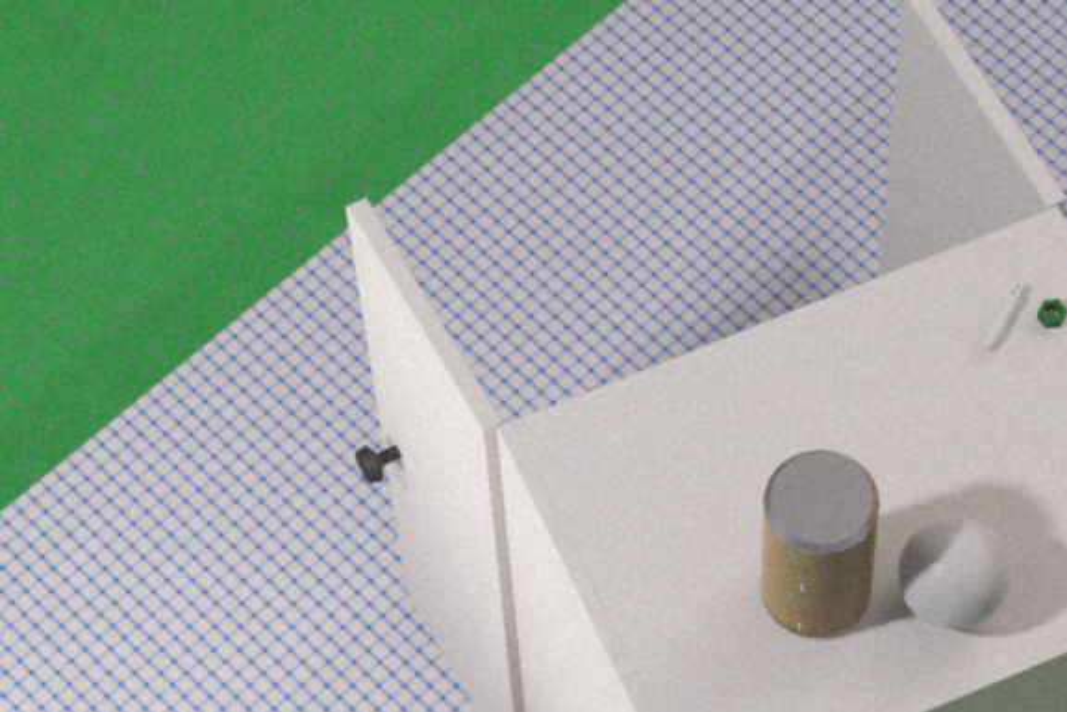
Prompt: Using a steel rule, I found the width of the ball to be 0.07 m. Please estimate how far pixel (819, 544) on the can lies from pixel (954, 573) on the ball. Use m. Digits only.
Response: 0.11

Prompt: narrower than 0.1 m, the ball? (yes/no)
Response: yes

